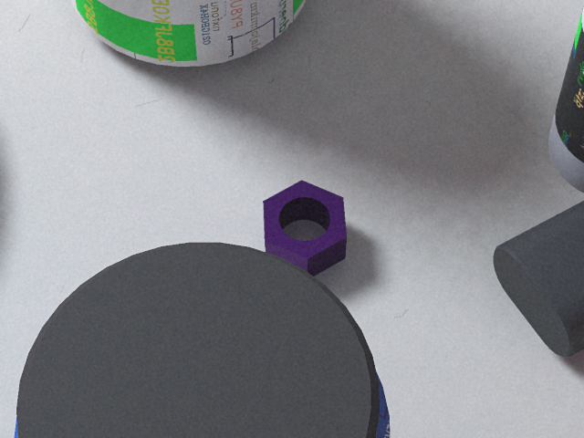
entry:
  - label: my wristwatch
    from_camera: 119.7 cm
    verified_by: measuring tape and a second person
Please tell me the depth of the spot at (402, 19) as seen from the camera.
50.9 cm.
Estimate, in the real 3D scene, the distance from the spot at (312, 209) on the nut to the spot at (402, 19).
9.2 cm.
